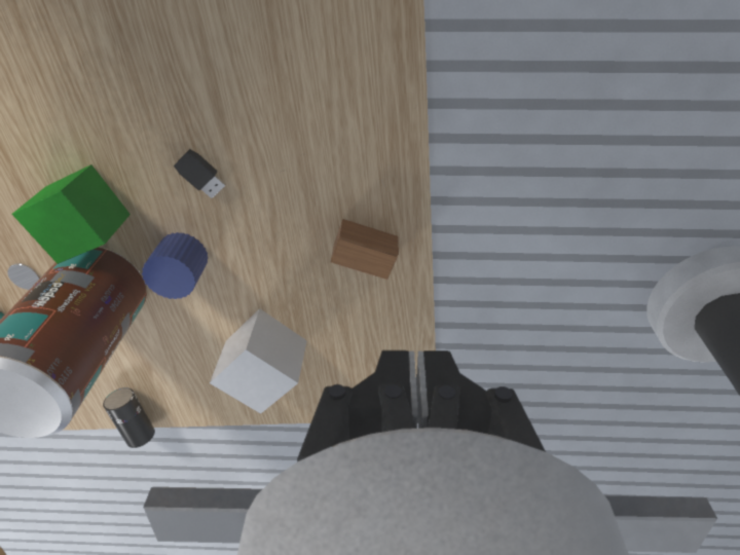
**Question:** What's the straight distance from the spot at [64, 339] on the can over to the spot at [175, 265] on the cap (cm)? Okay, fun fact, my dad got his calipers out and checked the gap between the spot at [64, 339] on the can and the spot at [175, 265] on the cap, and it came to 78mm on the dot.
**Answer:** 7.8 centimetres

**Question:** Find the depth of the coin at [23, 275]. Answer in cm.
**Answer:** ~40.1 centimetres

